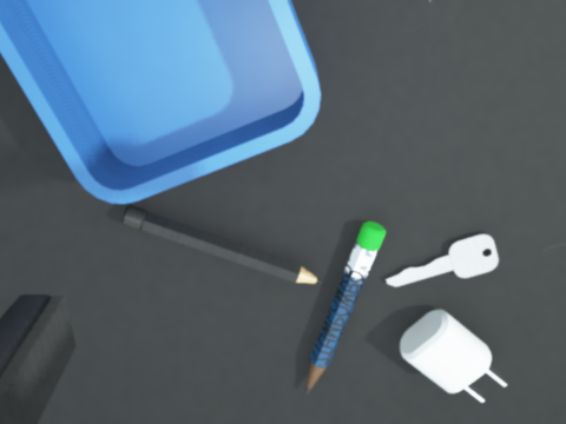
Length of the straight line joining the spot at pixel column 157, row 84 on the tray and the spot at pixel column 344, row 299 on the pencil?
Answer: 11.7 centimeters
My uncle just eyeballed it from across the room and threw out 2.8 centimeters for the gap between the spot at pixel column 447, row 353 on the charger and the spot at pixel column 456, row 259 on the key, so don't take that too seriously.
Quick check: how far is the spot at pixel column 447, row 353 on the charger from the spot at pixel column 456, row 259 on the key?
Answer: 4 centimeters
